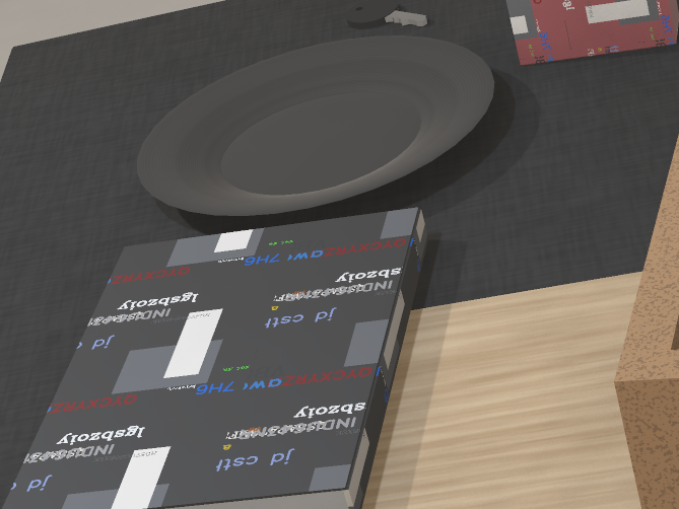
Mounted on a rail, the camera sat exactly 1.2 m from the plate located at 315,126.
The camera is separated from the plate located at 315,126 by 1.2 m.
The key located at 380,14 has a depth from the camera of 1.311 m.
